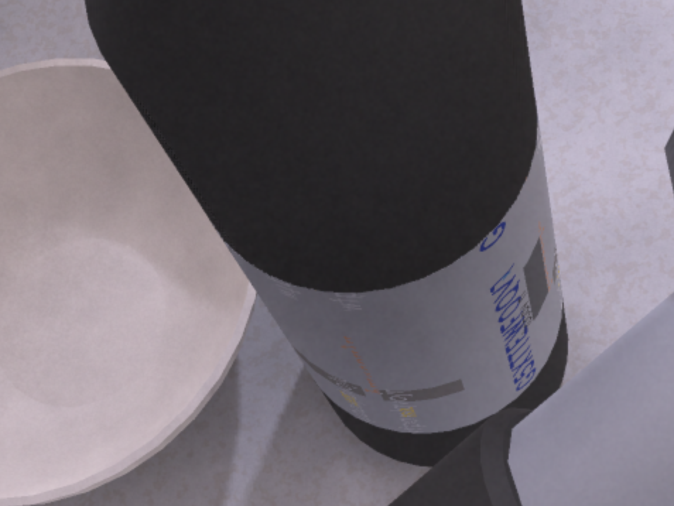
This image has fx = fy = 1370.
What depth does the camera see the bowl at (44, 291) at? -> approximately 51.8 cm
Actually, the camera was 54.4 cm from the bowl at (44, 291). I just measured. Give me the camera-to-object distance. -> 54.4 cm
